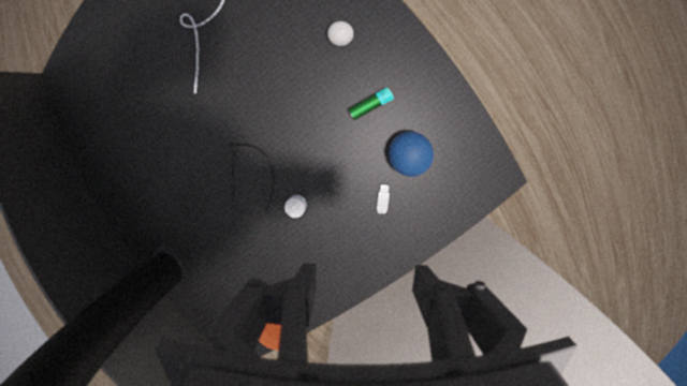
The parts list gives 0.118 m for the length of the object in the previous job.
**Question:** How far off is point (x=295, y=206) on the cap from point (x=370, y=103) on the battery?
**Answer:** around 0.202 m

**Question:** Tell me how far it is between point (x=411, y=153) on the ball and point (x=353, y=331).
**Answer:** around 0.87 m

